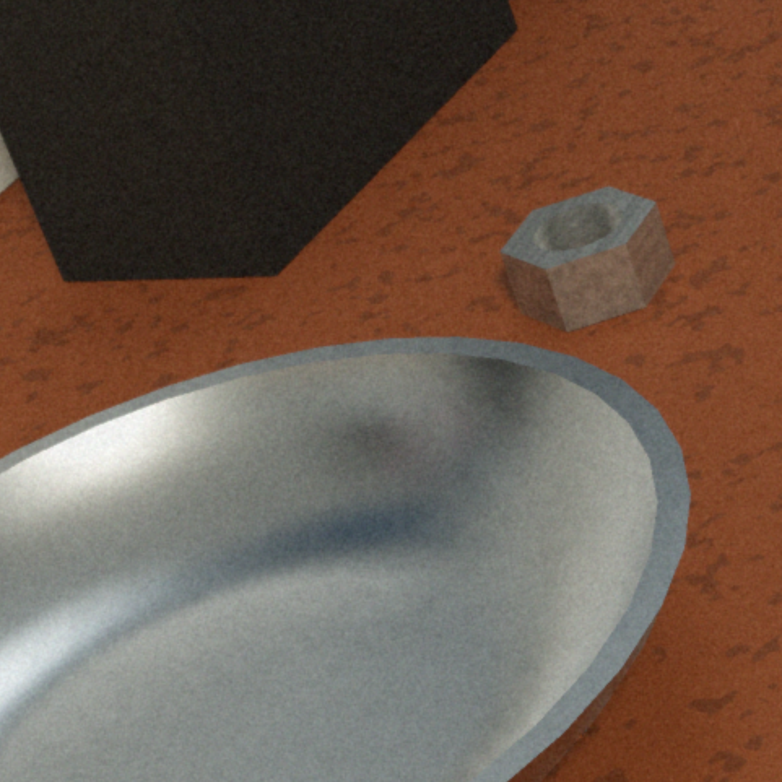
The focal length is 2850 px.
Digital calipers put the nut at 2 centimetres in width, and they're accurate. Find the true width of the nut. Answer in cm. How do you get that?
Actual size = 2.0 cm (from the question)
So the width is 2.0 cm.
